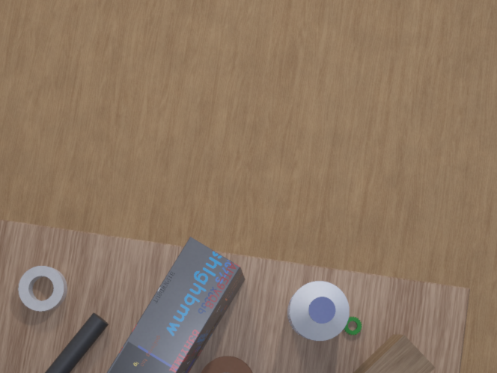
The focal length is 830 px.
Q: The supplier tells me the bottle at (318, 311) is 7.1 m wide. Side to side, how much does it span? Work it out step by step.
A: 7.1 m can't be right, so I'll go by the picture.
Depth ≈ 96.9 cm
Opposite edges: (287, 310), (349, 310)
Apparent span = 349 - 287 = 62 px
Real span = depth × apparent span / focal length = 96.9 × 62 / 830 = 7.2 cm
